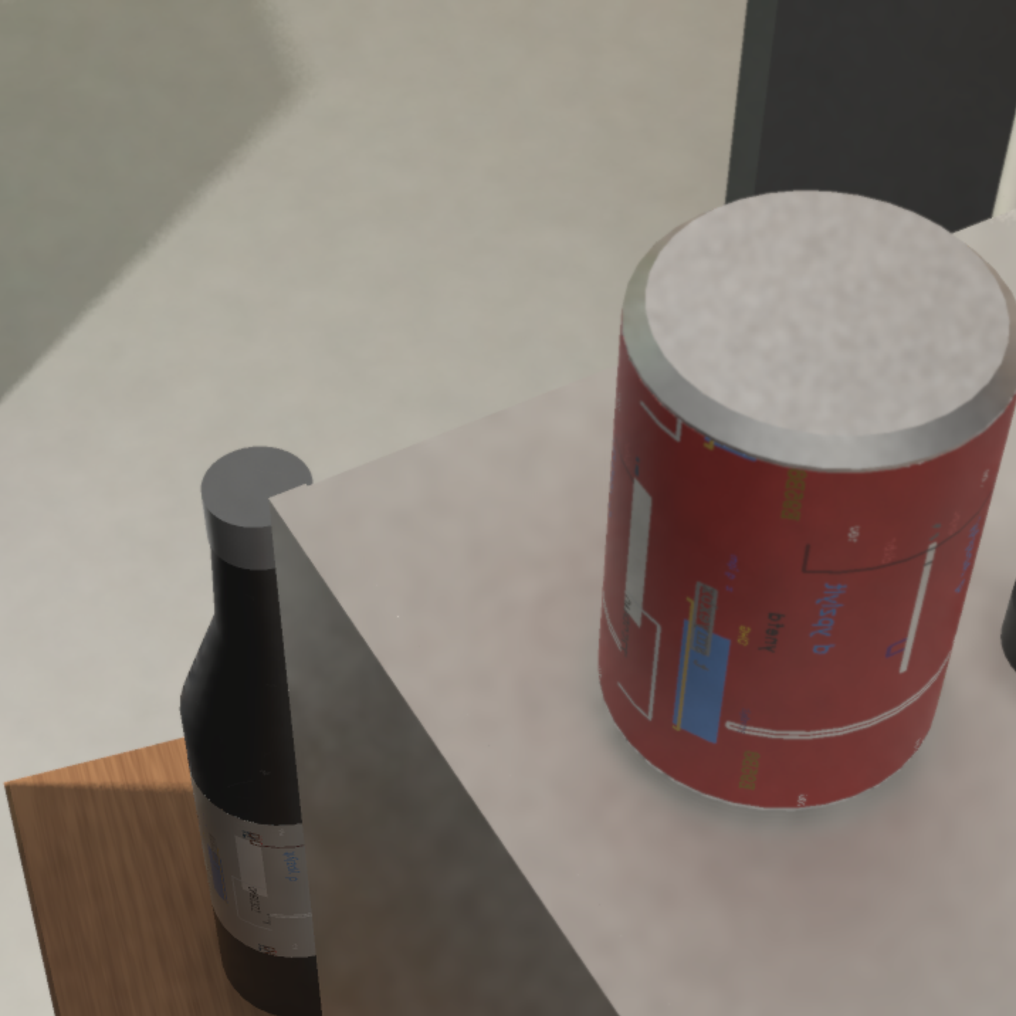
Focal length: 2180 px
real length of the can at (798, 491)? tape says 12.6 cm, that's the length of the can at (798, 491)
12.6 cm
